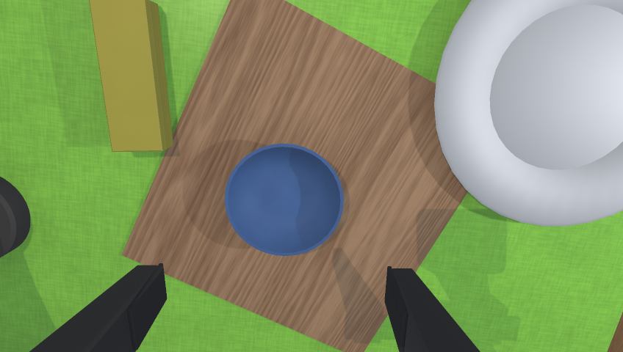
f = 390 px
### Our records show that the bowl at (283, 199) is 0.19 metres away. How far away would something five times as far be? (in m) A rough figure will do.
0.95 metres

